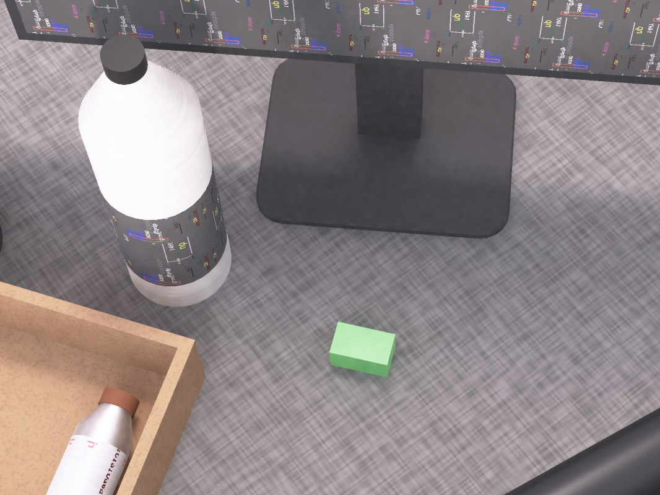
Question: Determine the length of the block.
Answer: Roughly 50 millimetres.

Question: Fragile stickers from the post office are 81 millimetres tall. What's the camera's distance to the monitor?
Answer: Roughly 1370 millimetres.

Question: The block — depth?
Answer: Roughly 1251 millimetres.

